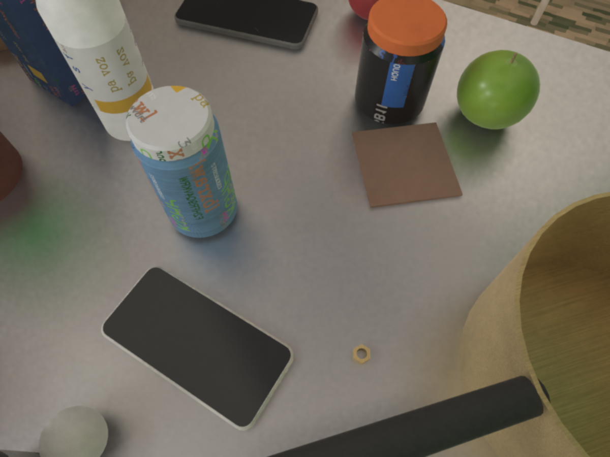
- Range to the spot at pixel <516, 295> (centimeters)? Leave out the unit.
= 27
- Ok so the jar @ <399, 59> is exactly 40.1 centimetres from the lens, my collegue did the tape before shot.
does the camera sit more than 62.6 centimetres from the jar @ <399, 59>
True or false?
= False.
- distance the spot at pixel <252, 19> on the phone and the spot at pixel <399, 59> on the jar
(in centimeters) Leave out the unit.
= 22.3
